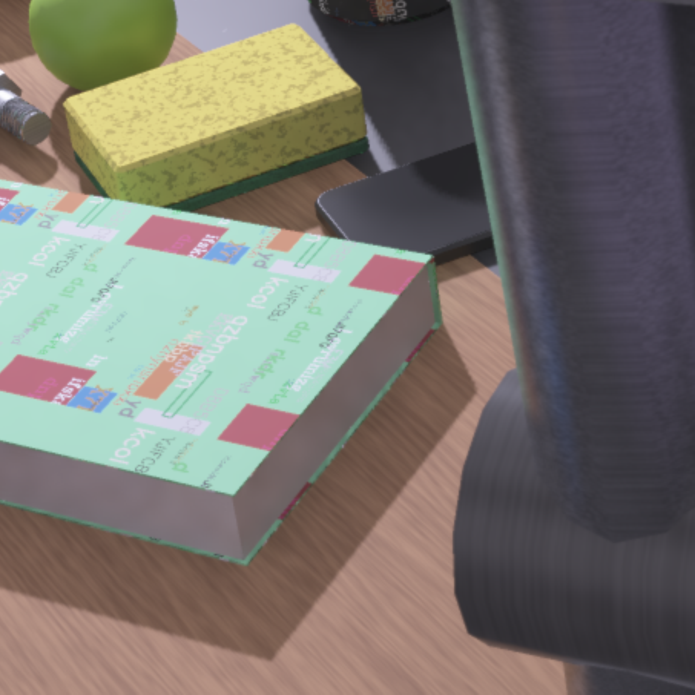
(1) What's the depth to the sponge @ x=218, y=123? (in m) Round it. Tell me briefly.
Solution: 1.2 m.
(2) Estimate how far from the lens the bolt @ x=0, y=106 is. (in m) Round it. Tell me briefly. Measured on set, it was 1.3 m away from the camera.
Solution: That's given as 1.3 m.
